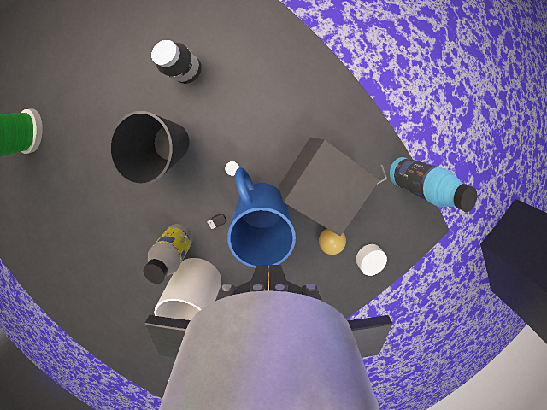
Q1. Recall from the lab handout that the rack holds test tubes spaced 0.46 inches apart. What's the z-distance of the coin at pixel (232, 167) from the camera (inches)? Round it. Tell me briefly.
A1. Estimated at 13 inches.

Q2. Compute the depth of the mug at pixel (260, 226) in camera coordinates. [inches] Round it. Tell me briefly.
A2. Approximately 14 inches.

